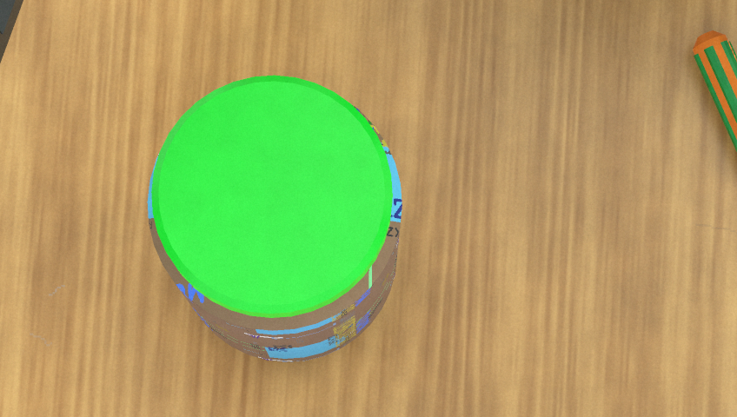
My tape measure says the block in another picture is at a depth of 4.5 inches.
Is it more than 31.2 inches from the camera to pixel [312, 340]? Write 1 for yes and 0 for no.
0
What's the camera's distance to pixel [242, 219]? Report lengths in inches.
23.5 inches
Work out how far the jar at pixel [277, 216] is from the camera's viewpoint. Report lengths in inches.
23.5 inches
